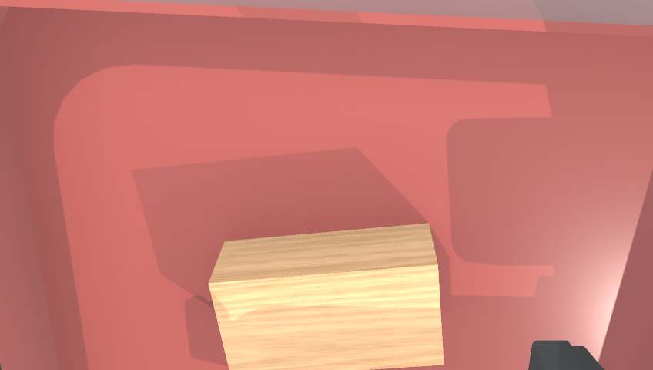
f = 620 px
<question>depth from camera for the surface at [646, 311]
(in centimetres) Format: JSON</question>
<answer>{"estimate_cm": 21.7}</answer>
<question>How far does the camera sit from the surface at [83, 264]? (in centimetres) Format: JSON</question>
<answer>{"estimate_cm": 21.9}</answer>
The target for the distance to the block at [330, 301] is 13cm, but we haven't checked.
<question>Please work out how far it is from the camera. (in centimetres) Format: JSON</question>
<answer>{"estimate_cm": 19}</answer>
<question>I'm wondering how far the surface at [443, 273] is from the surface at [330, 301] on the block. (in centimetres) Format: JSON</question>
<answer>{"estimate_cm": 4.6}</answer>
